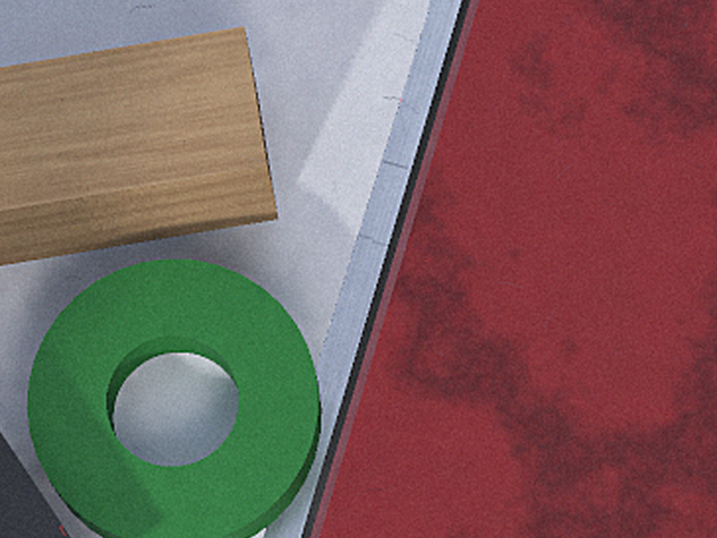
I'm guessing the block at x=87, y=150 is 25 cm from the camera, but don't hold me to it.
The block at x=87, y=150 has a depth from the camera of 90.6 cm.
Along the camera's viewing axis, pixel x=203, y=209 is 93.4 cm out.
